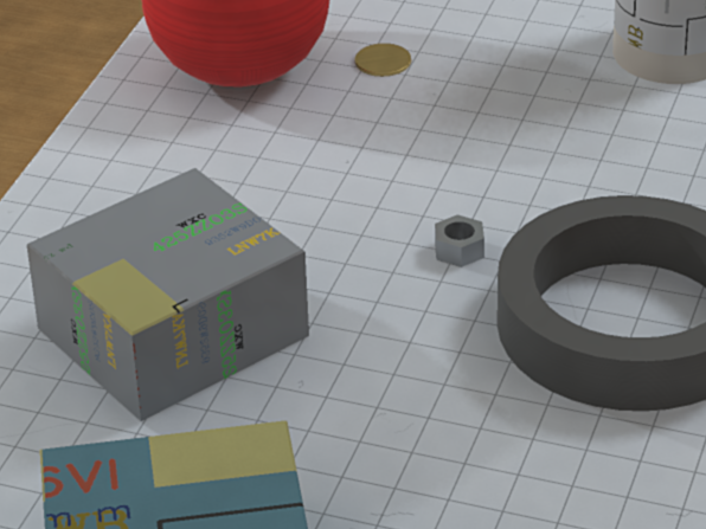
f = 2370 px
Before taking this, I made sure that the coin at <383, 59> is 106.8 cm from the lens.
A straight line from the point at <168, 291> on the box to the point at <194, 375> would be 3.5 cm long.
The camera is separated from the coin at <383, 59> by 106.8 cm.
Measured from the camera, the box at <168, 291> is 87.1 cm away.
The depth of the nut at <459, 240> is 94.5 cm.
